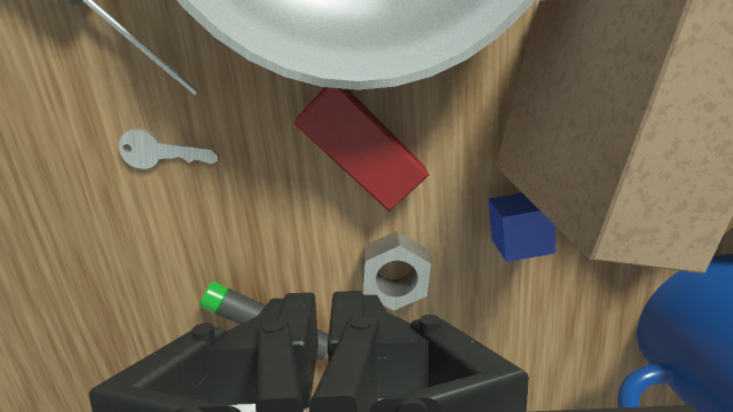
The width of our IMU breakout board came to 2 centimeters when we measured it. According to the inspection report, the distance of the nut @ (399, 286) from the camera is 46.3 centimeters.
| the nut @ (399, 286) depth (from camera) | 46.3 centimeters. |
